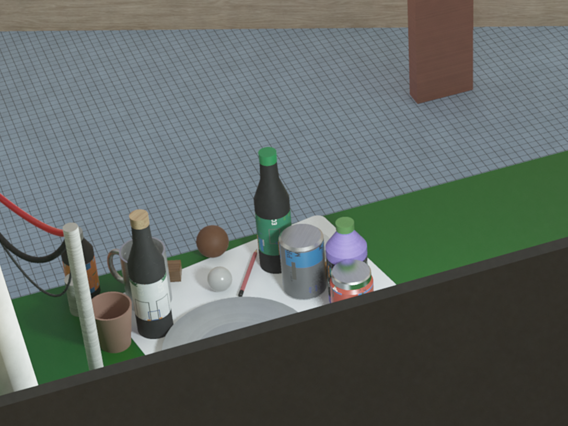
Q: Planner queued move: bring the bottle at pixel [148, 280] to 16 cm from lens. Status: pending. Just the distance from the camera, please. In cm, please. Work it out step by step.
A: Physical size ≈ 5.8 cm
Edges: (129, 276), (165, 271)
Apparent size = √((165 - 129)² + (276 - 271)²) = 36 px
Focal length ≈ 1620 px
Distance = focal length · physical size / apparent size = 1620 · 5.8 / 36 = 261.0 cm
